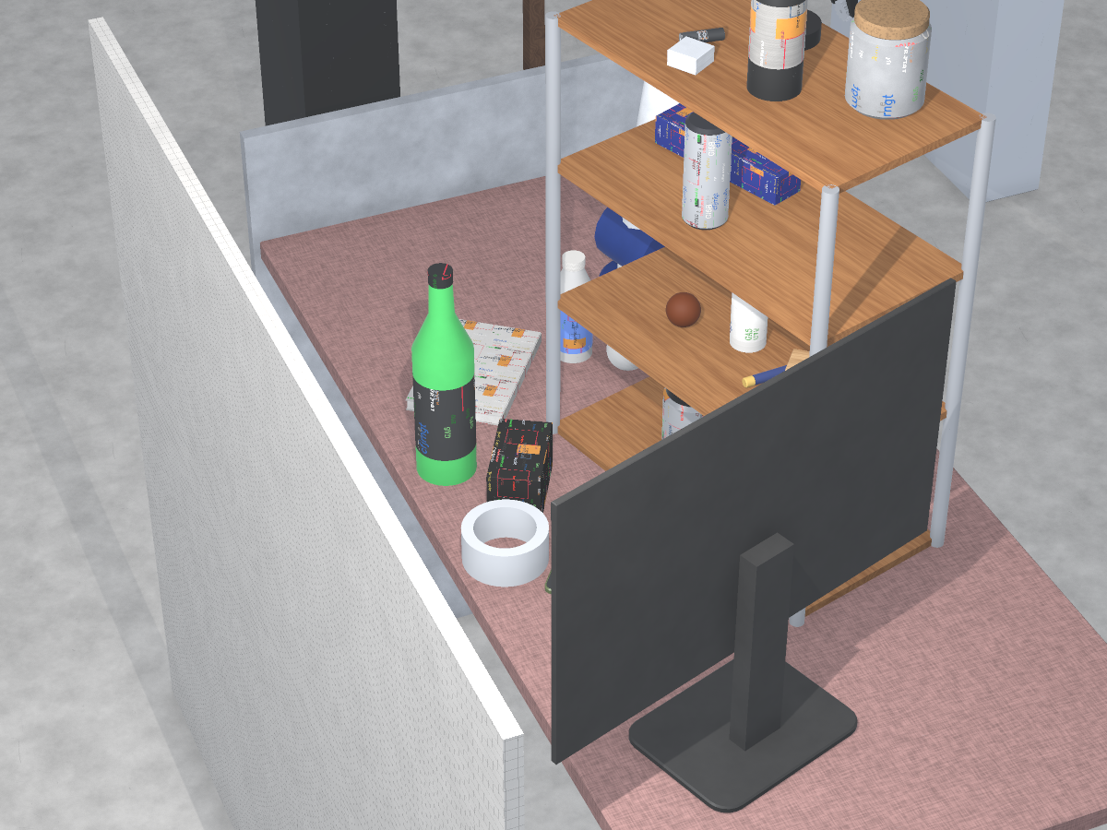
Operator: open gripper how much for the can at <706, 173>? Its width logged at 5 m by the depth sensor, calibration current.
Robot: That 5 m doesn't fit this picture. I'd estimate 5 cm.
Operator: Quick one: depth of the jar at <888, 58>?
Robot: 271 cm
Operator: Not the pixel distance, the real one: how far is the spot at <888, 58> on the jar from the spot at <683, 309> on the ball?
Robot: 51 cm
